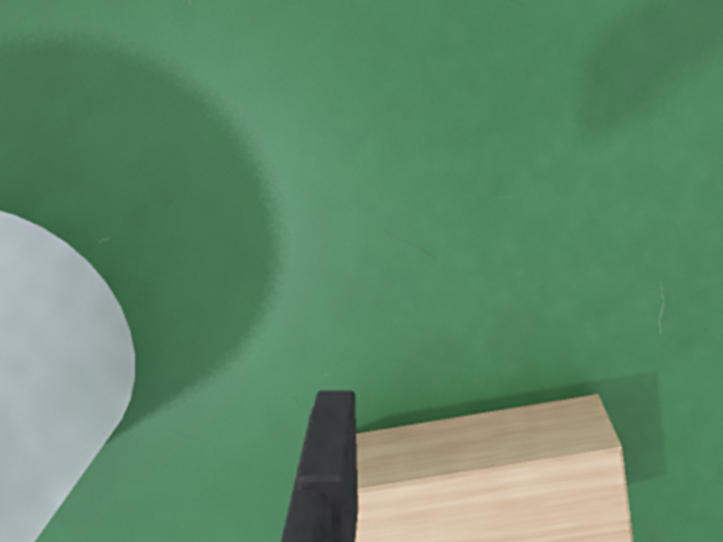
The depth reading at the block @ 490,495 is 197 mm.
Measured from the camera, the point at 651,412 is 216 mm away.
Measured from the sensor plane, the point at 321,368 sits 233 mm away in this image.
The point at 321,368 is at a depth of 233 mm.
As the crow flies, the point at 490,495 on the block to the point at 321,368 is 66 mm.
